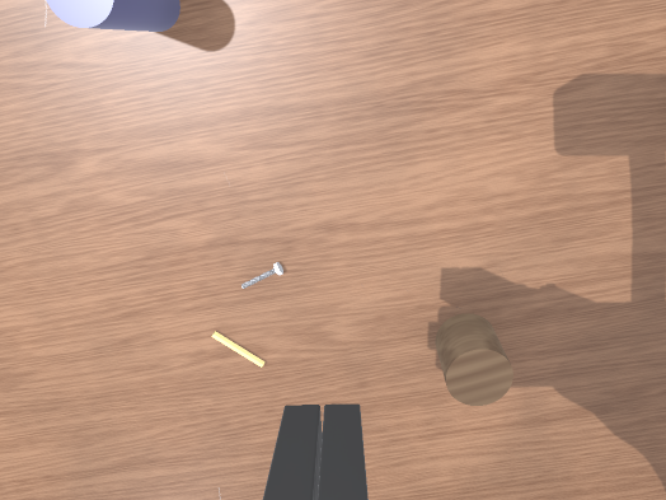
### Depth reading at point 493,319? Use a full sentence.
The depth of point 493,319 is 0.317 m.

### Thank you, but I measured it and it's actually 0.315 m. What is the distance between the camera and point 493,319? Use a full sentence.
The z-distance from the camera to point 493,319 is 0.315 m.

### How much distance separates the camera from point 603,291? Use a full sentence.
The depth of point 603,291 is 0.306 m.

